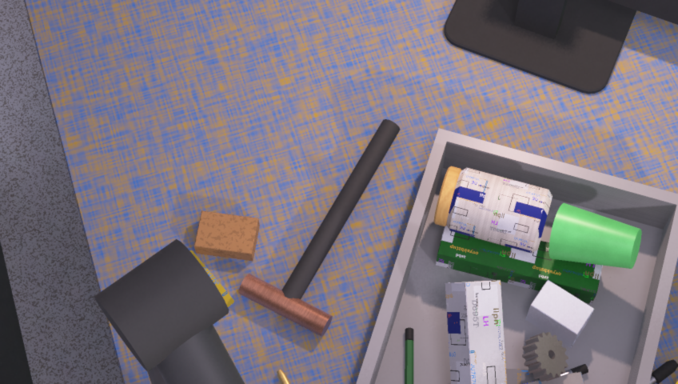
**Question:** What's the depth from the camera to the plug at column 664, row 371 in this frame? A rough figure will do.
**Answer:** 1.4 m.

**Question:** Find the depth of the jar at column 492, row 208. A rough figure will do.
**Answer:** 1.4 m.

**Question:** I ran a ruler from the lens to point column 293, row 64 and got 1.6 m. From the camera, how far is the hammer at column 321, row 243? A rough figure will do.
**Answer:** 1.5 m.

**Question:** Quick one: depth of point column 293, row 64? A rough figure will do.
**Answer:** 1.6 m.

